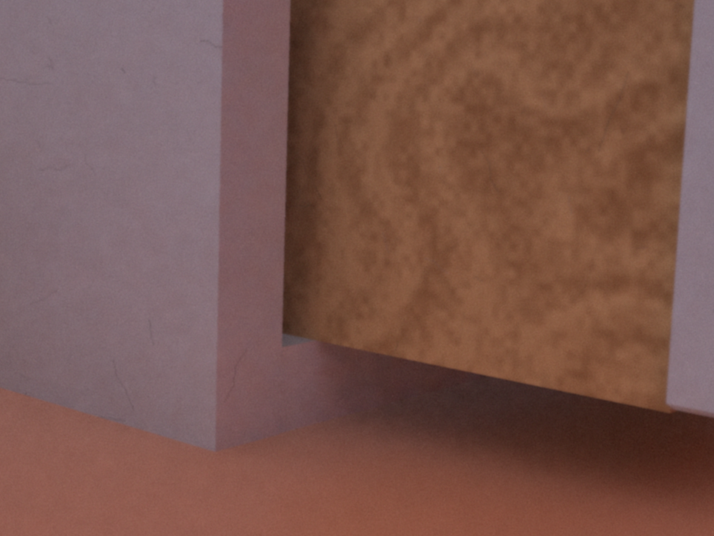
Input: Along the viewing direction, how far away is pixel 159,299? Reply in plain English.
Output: Maybe 0.248 metres.
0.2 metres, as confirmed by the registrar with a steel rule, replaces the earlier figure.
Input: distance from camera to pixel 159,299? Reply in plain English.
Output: It's 0.2 metres away.
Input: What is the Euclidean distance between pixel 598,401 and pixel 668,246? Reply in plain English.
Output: I get 0.072 metres.
